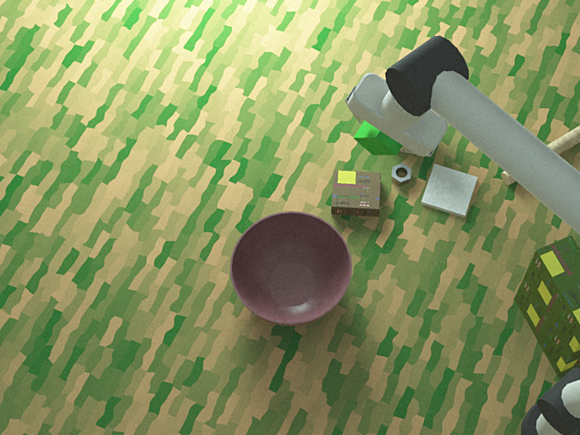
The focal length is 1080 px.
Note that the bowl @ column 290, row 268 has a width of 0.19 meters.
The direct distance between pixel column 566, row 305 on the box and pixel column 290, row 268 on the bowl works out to 0.47 meters.
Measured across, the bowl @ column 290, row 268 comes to 0.19 meters.
